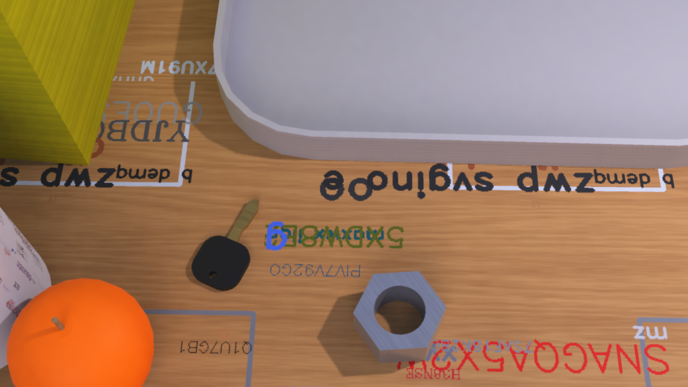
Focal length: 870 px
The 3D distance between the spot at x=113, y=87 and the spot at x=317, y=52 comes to 12 centimetres.
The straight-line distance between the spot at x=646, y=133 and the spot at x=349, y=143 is 16.4 centimetres.
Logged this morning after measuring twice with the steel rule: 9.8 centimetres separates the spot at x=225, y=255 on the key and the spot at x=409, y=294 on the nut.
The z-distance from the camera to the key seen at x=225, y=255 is 45.1 centimetres.
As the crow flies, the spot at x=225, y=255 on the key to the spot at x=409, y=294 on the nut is 9.8 centimetres.
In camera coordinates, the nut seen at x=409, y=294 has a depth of 42.8 centimetres.
